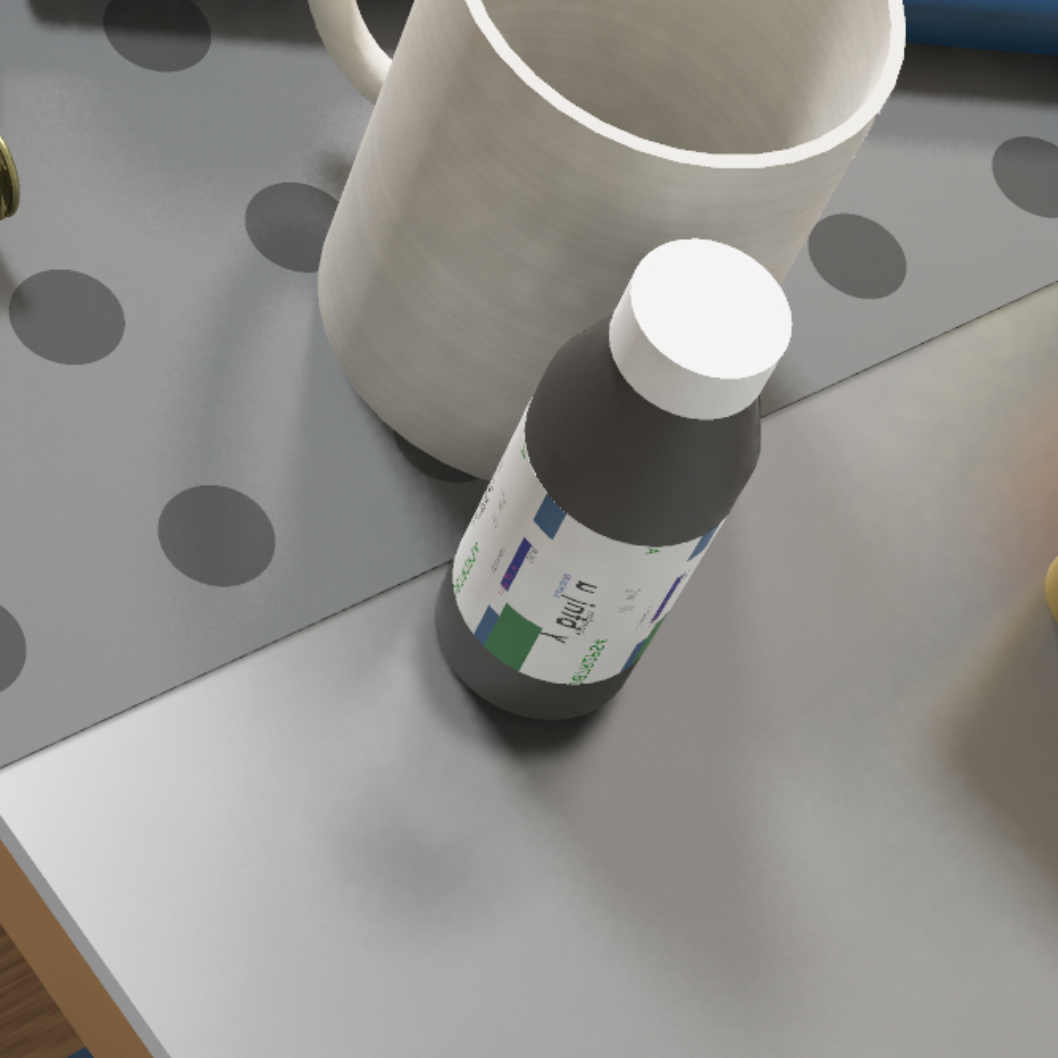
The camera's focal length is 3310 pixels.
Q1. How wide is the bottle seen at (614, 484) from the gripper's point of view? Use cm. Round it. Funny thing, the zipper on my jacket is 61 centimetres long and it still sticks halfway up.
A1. 4 centimetres.

